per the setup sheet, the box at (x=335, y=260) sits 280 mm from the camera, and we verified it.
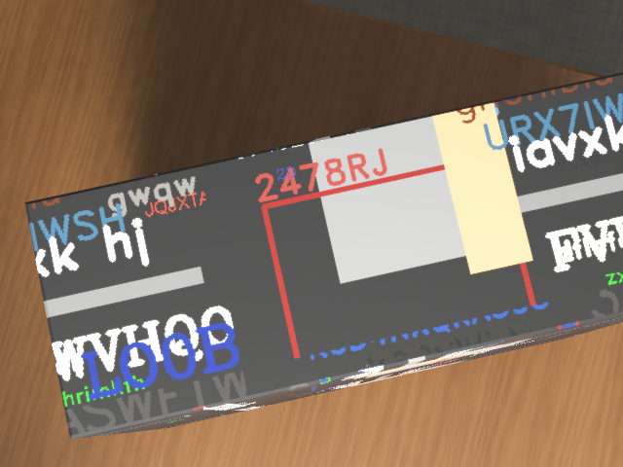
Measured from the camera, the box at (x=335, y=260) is 280 mm away.
